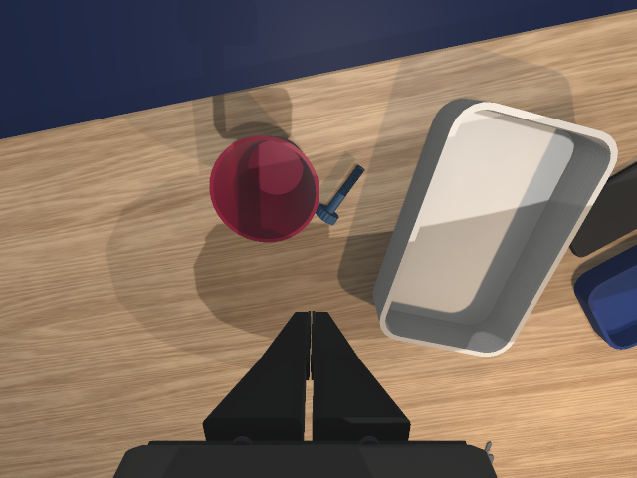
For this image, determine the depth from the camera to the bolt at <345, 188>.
35.2 centimeters.

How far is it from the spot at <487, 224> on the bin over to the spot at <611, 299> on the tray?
18.7 centimeters.

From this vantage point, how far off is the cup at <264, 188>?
36.3 centimeters.

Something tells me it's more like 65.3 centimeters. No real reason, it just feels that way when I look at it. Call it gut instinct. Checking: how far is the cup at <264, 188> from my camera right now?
36.3 centimeters.

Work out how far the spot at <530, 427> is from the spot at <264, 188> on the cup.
49.8 centimeters.

